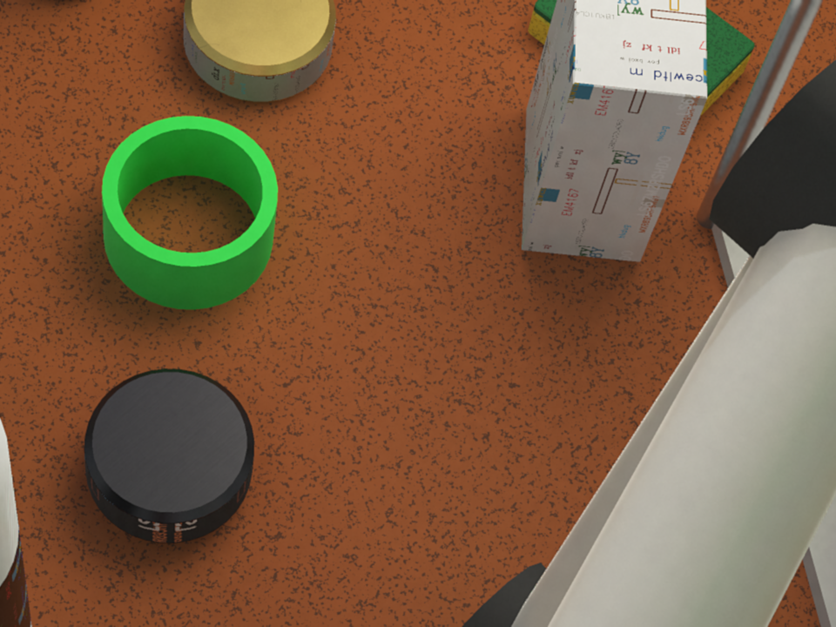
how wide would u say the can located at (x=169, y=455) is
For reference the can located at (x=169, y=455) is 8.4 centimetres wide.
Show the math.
Actual size = 8.4 cm (from the question)
So the width is 8.4 cm.
